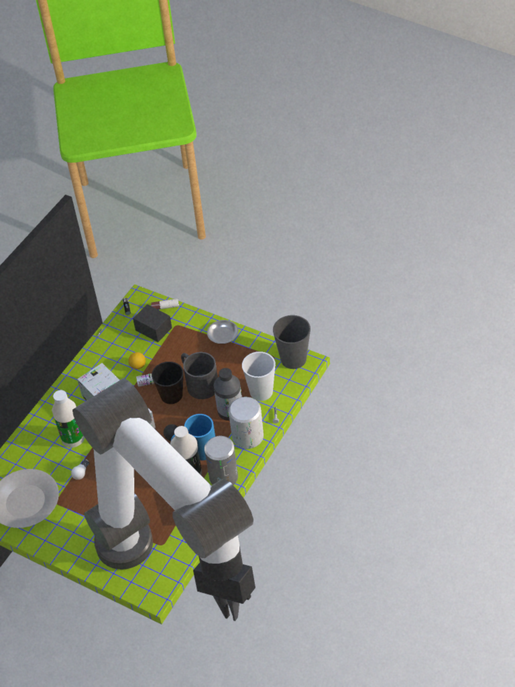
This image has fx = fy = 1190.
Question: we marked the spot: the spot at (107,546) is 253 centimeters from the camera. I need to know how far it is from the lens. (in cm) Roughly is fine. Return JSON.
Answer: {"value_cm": 253}

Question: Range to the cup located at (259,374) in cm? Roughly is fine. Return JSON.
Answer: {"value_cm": 290}

